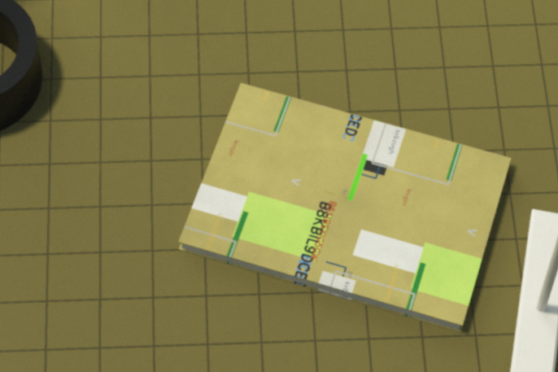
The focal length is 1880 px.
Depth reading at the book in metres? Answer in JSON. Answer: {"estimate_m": 1.4}
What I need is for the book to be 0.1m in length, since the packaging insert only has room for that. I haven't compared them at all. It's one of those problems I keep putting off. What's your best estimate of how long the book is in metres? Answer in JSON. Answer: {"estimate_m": 0.2}
